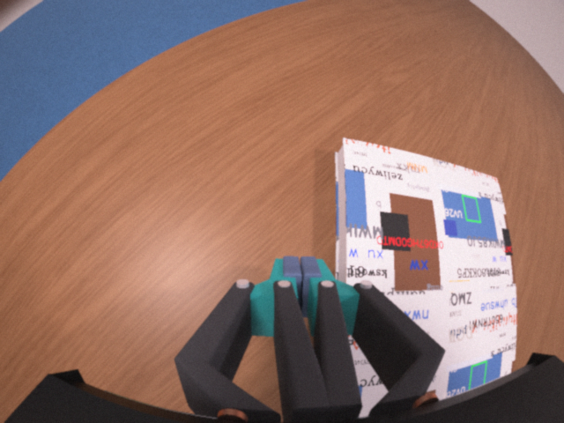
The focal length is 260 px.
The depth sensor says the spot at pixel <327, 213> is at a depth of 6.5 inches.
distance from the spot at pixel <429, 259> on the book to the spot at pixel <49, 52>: 90.3 inches
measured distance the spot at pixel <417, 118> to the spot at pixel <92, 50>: 70 inches
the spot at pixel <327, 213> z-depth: 6.5 inches
